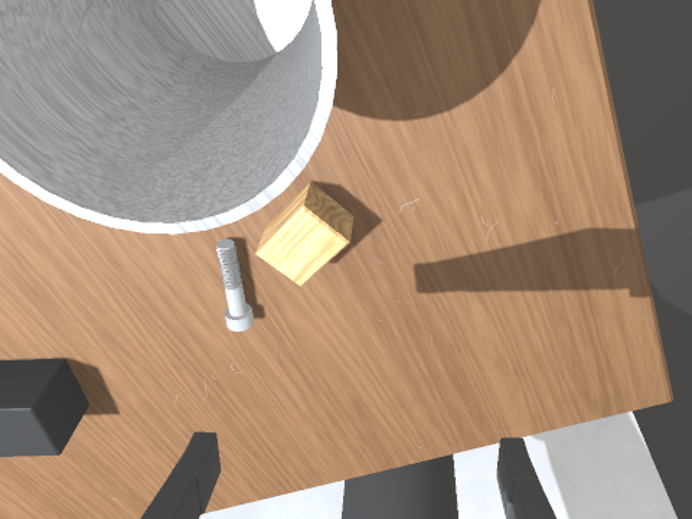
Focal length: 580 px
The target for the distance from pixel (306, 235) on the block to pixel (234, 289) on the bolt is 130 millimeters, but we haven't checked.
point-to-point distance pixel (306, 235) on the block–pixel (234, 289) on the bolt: 53 millimeters
